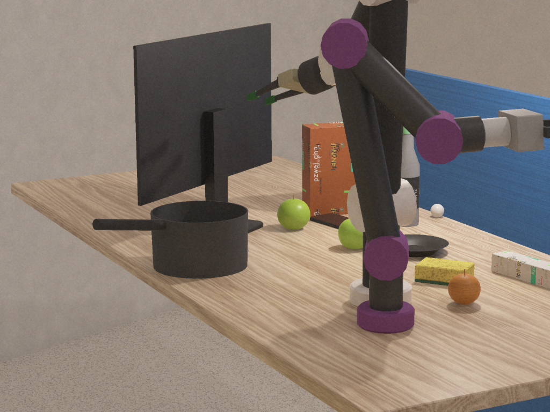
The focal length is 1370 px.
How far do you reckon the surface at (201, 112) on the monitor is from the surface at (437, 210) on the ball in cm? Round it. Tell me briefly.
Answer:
62 cm
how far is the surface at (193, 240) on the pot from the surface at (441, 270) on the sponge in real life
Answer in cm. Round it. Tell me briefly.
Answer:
49 cm
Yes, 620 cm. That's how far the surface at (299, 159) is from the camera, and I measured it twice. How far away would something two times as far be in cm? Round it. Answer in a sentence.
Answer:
It works out to 1240 cm.
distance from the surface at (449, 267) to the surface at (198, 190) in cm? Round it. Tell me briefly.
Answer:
103 cm
